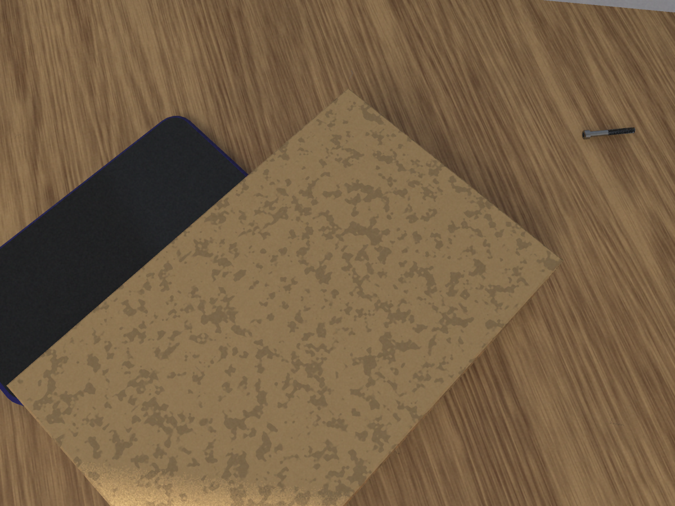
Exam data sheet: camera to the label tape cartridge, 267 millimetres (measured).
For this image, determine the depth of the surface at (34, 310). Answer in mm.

300 millimetres

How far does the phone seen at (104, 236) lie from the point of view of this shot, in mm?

313 millimetres

